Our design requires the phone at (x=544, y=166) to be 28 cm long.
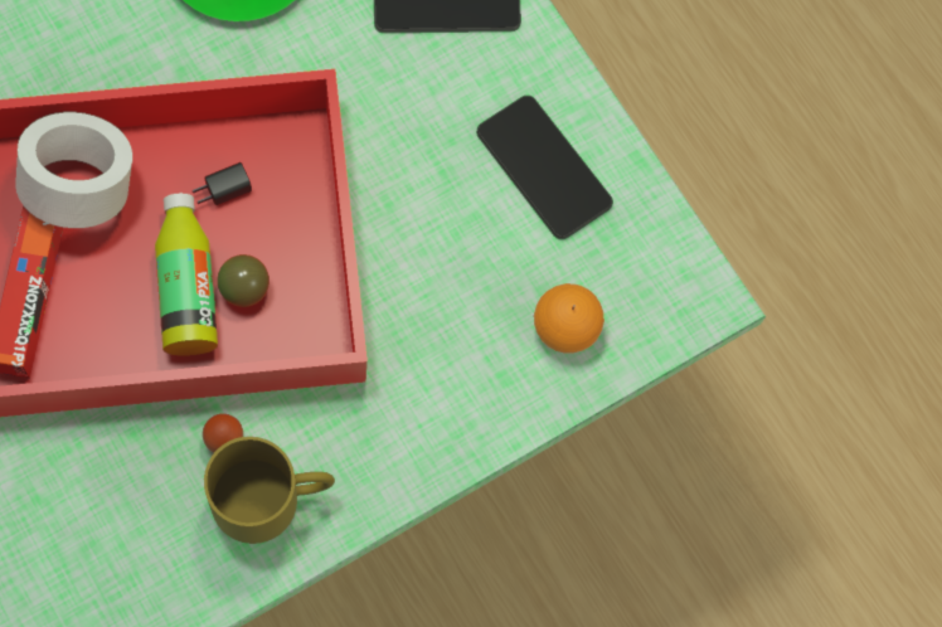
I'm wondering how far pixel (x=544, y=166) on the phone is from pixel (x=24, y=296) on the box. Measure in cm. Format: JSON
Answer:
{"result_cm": 53}
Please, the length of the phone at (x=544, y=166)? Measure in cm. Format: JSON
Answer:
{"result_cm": 15}
